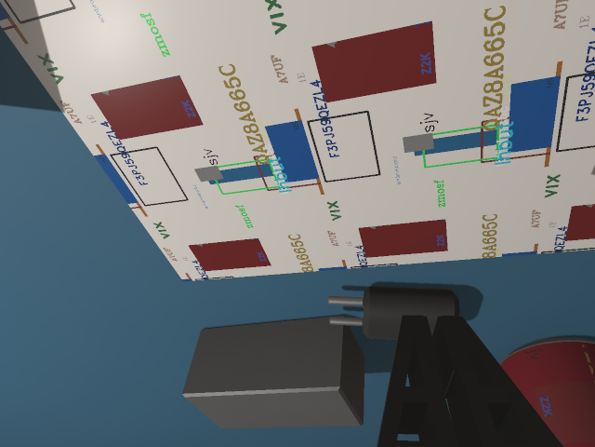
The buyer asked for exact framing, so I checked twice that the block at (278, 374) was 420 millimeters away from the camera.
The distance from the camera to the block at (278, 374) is 420 millimeters.
